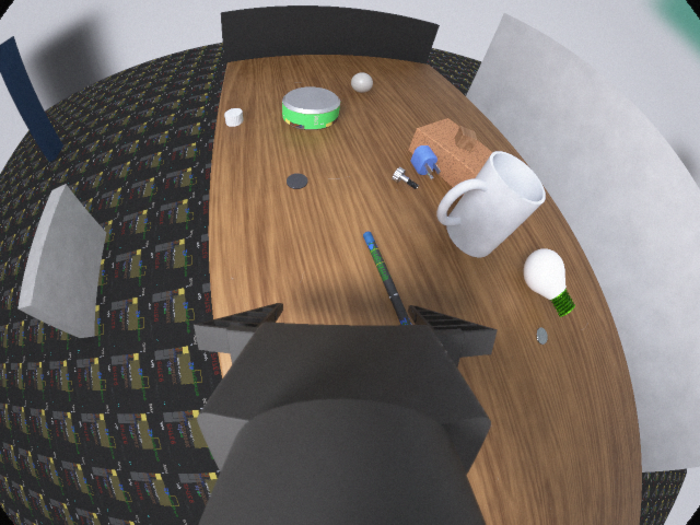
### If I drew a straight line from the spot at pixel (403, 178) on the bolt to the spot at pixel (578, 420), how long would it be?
It's about 38.4 cm.

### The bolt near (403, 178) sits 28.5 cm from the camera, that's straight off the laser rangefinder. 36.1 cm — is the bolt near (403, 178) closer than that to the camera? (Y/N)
Y

